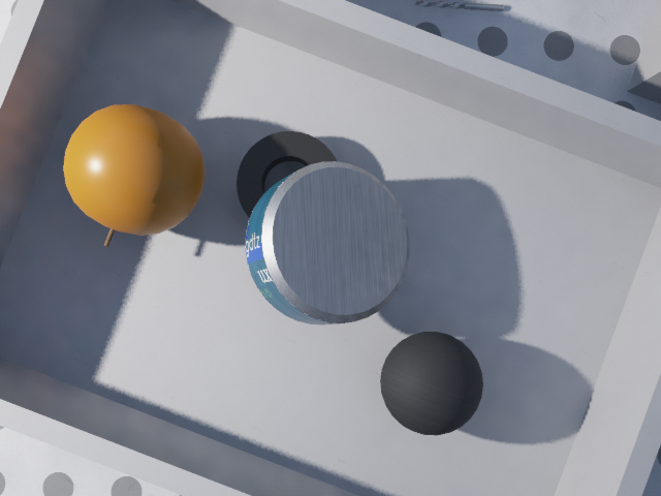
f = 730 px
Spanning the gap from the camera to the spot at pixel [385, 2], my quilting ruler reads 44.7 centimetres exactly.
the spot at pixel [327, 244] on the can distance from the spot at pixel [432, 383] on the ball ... 9.1 centimetres.
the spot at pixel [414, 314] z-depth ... 43.8 centimetres.
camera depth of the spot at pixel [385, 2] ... 44.7 centimetres.
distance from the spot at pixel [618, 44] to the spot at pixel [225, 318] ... 29 centimetres.
